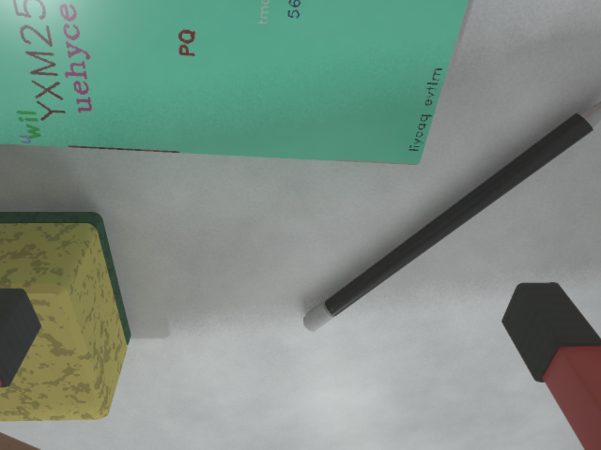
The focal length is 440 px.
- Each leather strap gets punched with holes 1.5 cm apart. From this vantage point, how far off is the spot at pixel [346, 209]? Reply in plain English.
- 16.2 cm from the camera.
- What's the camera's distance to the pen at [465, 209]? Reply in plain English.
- 15.9 cm or so.
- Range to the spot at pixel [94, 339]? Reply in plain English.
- 14.5 cm.
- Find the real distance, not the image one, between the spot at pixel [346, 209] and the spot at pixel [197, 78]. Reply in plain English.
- Straight line: 7.6 cm.
